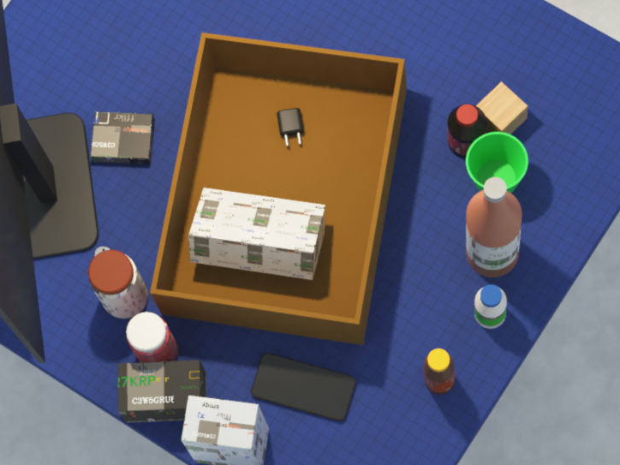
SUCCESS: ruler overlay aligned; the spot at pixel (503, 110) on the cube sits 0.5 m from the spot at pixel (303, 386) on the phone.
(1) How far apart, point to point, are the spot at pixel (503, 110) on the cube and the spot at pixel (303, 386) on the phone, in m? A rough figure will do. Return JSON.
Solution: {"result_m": 0.5}
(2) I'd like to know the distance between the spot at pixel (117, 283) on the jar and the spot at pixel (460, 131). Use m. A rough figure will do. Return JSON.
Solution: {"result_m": 0.5}
